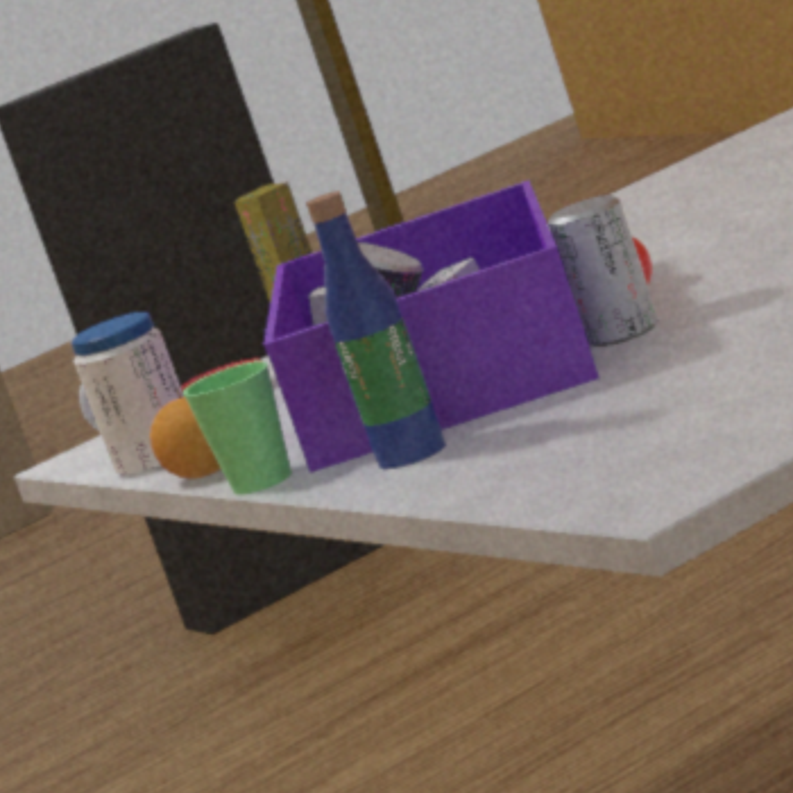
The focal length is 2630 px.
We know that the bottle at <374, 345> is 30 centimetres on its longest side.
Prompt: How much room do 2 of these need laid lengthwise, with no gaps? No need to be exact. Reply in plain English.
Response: That comes to 60 centimetres.

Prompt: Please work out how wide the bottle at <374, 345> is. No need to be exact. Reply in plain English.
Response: The width of the bottle at <374, 345> is 7 centimetres.

